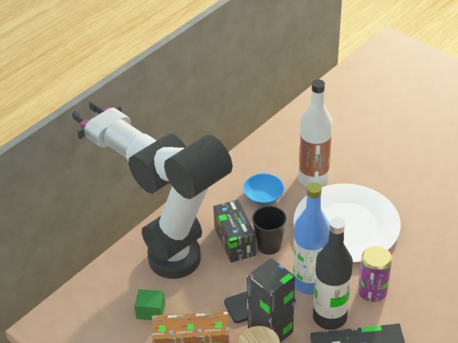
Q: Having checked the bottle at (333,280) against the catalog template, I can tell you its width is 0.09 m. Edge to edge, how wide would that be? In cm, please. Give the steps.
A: Real size = 9.0 cm (your figure)
There's nothing to calculate: the width is 9.0 cm.
